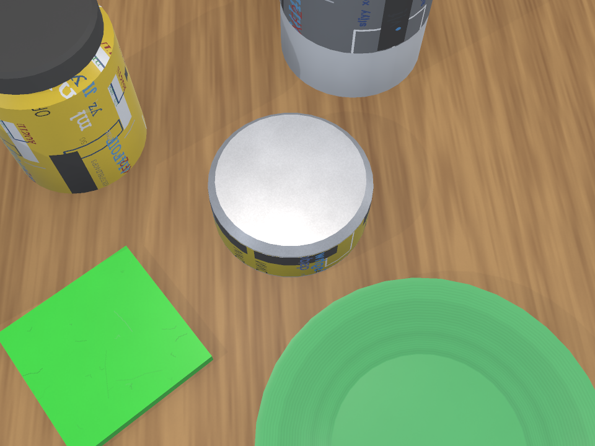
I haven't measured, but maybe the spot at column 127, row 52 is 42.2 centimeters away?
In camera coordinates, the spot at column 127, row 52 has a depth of 42 centimeters.
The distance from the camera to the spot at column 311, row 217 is 33 centimeters.
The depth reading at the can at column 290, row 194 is 33.6 centimeters.
